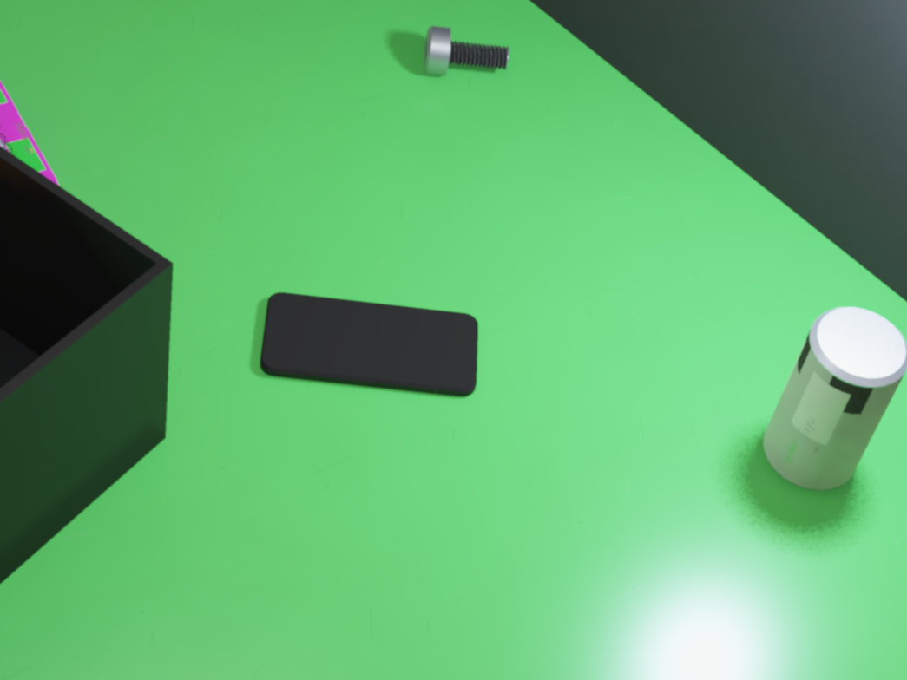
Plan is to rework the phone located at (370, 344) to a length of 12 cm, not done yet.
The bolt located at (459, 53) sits 146.1 cm from the camera.
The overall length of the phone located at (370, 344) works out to 14.6 cm.
